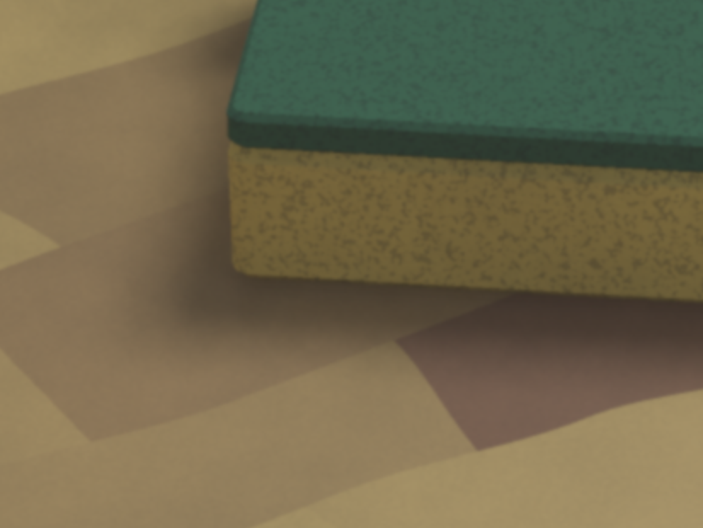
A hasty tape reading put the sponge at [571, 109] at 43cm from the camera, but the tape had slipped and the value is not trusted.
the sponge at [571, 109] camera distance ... 49.7cm
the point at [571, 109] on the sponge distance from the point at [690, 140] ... 1.8cm
